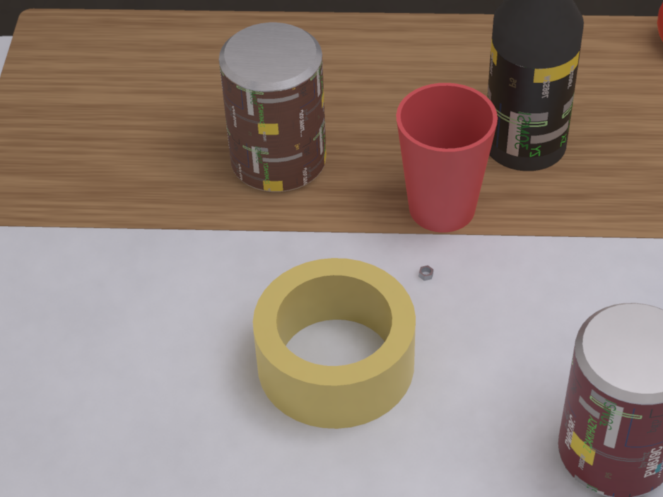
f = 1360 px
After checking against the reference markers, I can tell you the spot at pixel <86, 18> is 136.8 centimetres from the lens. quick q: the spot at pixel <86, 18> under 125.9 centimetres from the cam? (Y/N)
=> N
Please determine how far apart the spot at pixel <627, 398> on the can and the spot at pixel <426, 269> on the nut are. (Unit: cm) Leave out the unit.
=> 27.8
